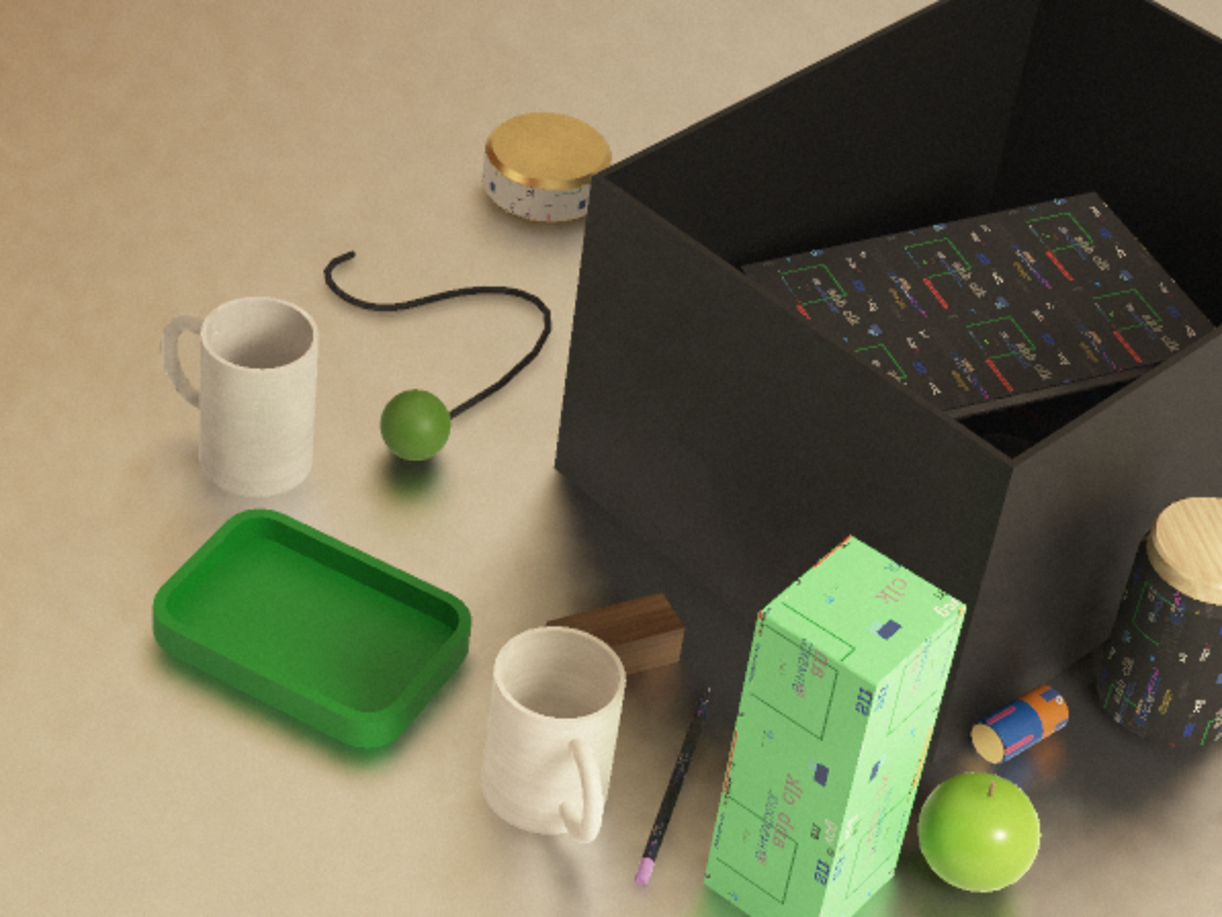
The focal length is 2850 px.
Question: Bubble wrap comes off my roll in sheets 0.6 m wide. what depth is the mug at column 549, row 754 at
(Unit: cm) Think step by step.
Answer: Real size ≈ 10.9 cm
Endpoints: (534, 832), (567, 628)
Size in the image = √((567 − 534)² + (832 − 628)²) = 207 px
Depth = focal length × real size / size in the image = 2850 × 10.9 / 207 = 150.1 cm
